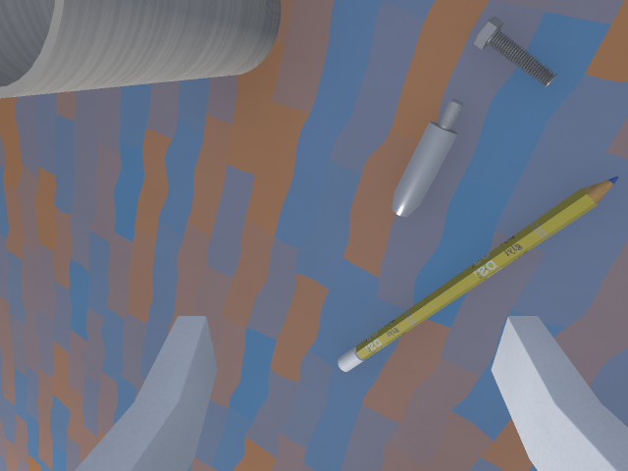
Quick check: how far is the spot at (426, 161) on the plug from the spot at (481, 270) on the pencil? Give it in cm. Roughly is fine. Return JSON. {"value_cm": 5}
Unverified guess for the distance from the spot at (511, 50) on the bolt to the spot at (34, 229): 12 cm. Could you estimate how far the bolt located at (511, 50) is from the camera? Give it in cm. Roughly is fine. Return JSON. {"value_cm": 15}
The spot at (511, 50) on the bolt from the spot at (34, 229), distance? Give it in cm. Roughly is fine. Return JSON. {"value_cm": 35}
